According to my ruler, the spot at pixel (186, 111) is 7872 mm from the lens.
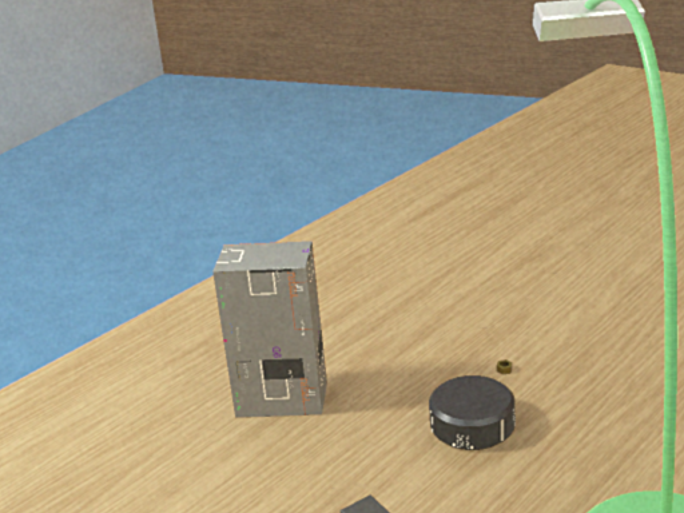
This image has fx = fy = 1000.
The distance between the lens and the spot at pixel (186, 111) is 7872 mm.
